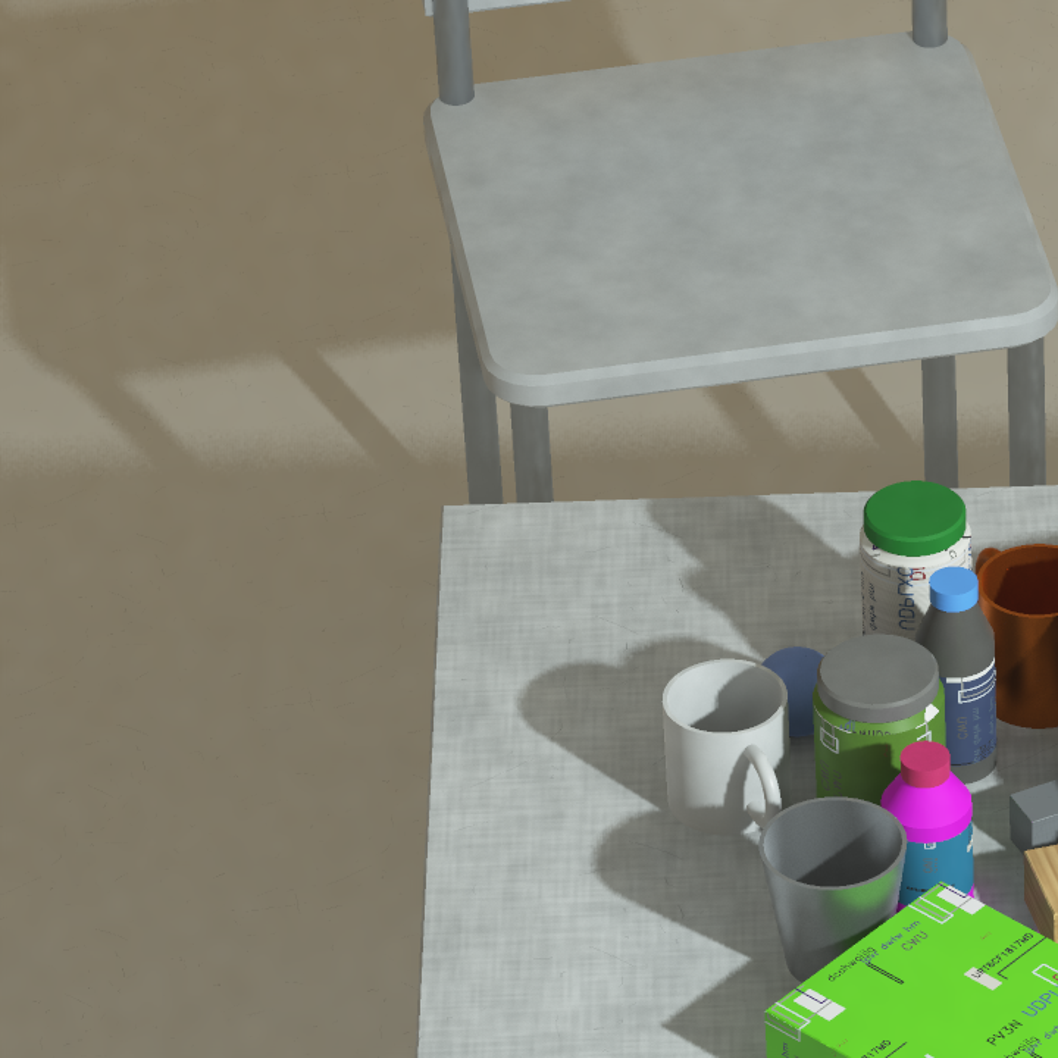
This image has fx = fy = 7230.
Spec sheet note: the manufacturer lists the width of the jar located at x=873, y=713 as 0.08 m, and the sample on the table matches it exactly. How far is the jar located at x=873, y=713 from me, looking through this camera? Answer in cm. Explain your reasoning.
Real size ≈ 8.0 cm (from the question)
Endpoints: (815, 722), (944, 718)
Apparent size = √((944 - 815)² + (722 - 718)²) = 129 px
Depth = focal length · real size / apparent size = 7230 · 8.0 / 129 = 448.4 cm
